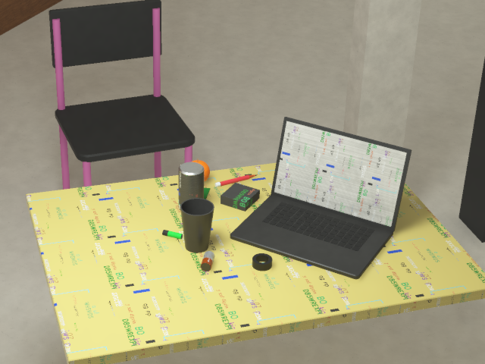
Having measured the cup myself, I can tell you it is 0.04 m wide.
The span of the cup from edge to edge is 0.04 m.
